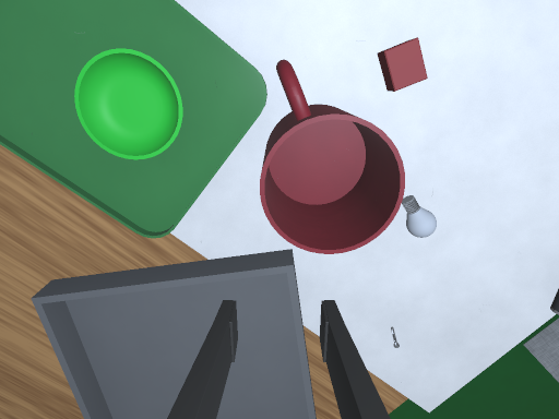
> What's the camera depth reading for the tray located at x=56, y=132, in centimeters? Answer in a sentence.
I'd say 29.5 centimetres.
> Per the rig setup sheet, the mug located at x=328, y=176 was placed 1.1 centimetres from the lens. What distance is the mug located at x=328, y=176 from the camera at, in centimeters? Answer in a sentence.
I think there's been a mix-up: it looks like 30.7 centimetres, not 1.1 centimetres.
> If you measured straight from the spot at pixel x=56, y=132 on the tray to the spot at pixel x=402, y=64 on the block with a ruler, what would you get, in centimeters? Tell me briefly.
Somewhere around 28.1 centimetres.
